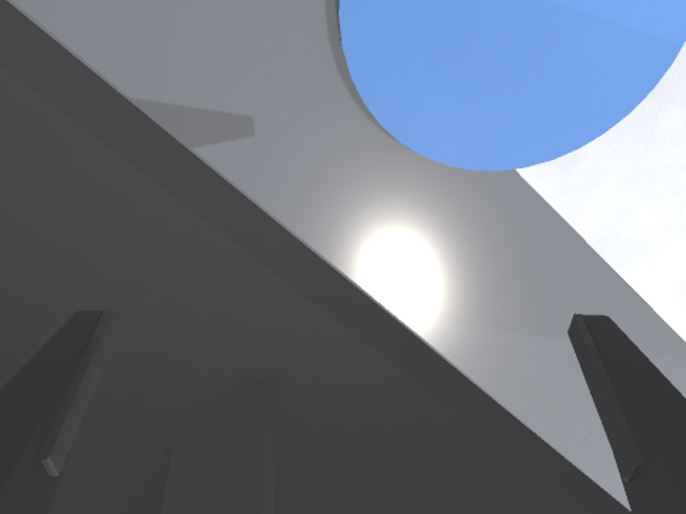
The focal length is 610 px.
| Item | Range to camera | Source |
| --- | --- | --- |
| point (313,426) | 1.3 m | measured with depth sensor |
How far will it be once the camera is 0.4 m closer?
It works out to 0.9 m.
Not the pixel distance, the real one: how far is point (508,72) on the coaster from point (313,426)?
1.24 m
